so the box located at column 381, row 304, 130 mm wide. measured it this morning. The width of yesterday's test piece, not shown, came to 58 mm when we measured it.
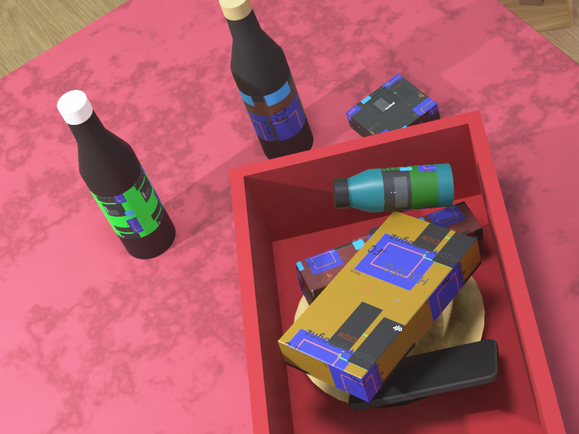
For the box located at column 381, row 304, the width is 130 mm.
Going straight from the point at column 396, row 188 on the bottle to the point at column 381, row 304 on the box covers 160 mm.
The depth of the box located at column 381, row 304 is 1390 mm.
